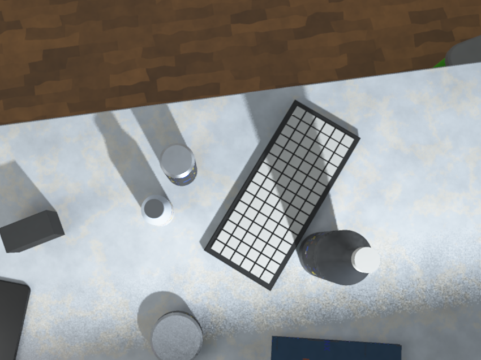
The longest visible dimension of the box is 94 millimeters.
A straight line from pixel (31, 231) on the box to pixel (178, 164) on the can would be 267 millimeters long.
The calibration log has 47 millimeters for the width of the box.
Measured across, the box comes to 47 millimeters.
